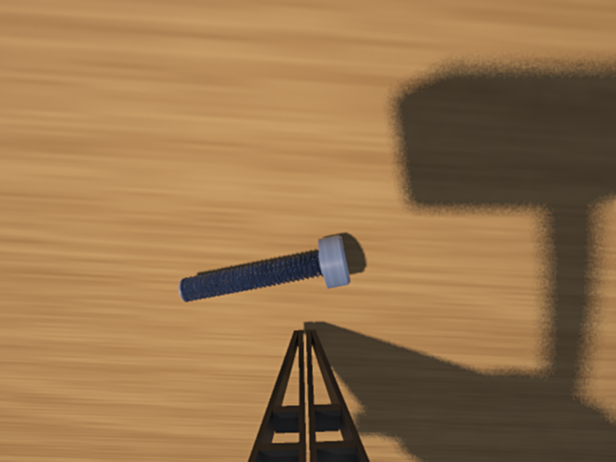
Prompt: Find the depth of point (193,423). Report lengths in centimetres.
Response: 16.3

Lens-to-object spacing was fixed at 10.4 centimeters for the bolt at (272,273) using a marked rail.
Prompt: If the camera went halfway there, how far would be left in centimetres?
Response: 5.2

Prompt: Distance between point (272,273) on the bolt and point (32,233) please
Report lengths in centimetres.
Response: 7.6

